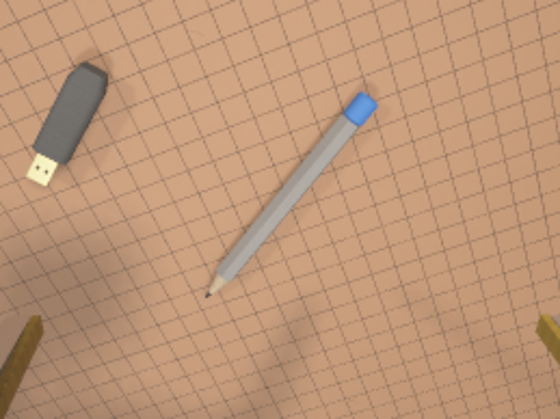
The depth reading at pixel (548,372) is 11.1 inches.
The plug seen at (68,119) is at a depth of 7.4 inches.
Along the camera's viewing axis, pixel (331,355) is 10.5 inches out.
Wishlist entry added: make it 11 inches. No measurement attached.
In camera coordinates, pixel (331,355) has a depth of 10.5 inches.
